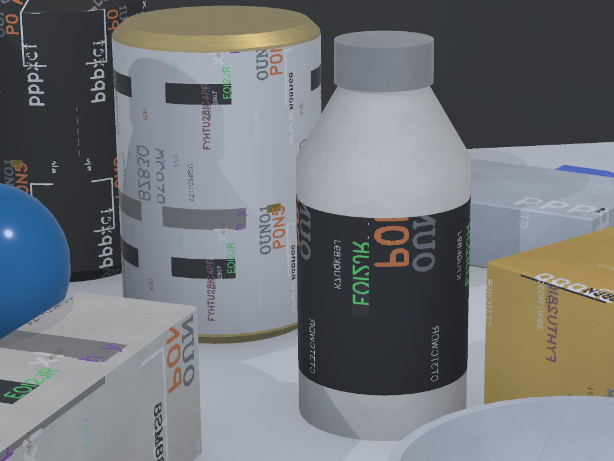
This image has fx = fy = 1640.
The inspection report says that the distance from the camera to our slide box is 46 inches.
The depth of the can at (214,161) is 22 inches.
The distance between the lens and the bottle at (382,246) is 19 inches.
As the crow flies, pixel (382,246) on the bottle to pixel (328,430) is 2.5 inches.
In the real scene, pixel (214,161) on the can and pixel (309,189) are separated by 3 inches, point to point.
